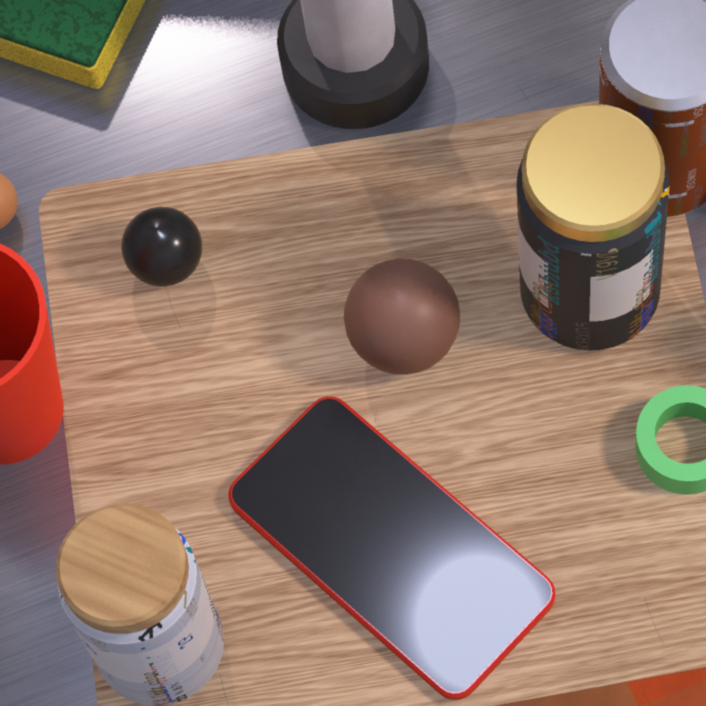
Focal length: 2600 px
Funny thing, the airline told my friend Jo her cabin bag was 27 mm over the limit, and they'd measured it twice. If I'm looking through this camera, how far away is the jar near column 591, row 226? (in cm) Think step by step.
Physical size ≈ 6.8 cm
Edges: (518, 227), (665, 227)
Size in the image = 665 - 518 = 147 px
Distance = focal length × physical size / size in the image = 2600 × 6.8 / 147 = 120.3 cm
